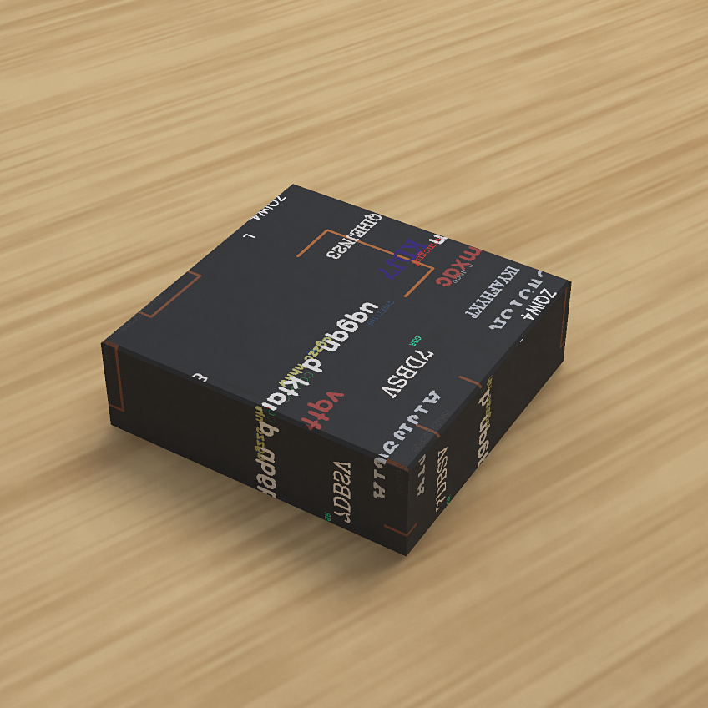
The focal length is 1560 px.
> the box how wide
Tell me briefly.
The box: about 88 millimetres.
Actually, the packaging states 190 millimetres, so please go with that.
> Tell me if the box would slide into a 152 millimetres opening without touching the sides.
no
